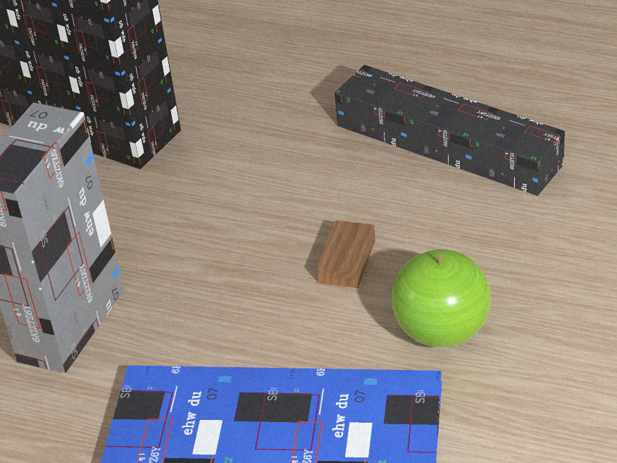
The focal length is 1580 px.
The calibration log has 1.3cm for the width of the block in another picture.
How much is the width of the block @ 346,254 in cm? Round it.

4cm.

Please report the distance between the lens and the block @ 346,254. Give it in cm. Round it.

122cm.

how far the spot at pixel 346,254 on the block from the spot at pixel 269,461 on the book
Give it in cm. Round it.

21cm.

